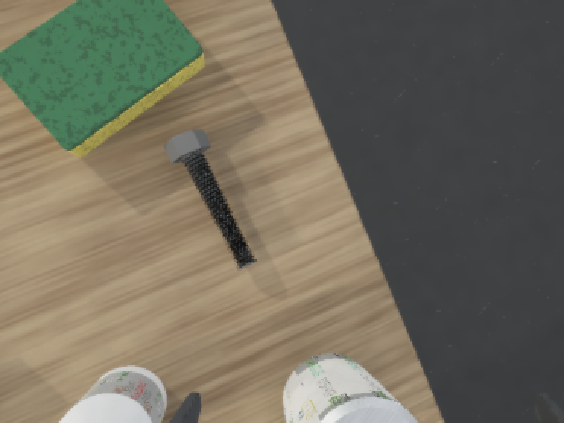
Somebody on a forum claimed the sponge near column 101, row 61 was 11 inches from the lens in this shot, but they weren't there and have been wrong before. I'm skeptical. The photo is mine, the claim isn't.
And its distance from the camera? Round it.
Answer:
approx. 14 inches
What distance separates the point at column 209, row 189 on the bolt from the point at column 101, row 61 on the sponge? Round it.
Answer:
approx. 4 inches
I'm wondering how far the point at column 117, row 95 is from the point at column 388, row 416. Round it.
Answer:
approx. 10 inches
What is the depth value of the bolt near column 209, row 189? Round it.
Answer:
approx. 15 inches
